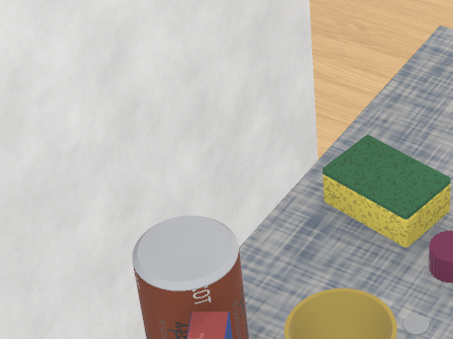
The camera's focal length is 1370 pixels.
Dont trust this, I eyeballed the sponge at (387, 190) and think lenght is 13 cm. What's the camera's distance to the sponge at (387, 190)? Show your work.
True size ≈ 10.0 cm
Edge pixels: (334, 159), (439, 219)
Apparent size = sqrt((439 - 334)^2 + (219 - 159)^2) = 121 px
Distance from the camera = focal length * true size / apparent size = 1370 * 10.0 / 121 = 113.2 cm
